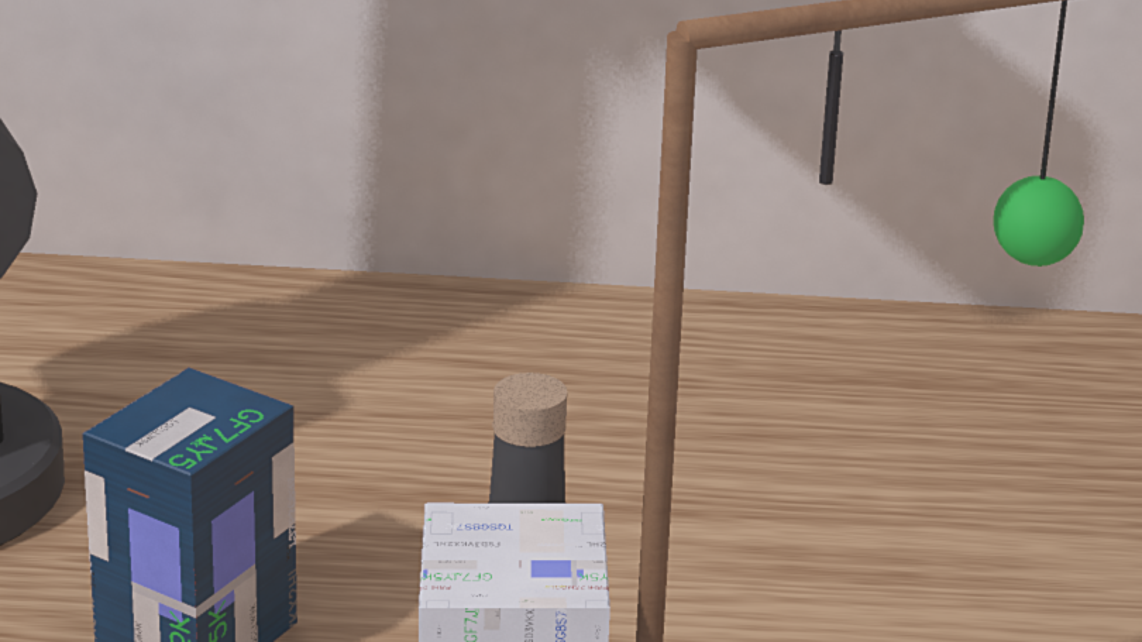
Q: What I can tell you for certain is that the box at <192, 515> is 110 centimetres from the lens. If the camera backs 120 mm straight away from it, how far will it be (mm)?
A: 1220 mm.
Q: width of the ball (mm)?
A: 40 mm.
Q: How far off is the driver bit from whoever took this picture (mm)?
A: 967 mm.
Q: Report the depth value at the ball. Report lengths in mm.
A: 1028 mm.
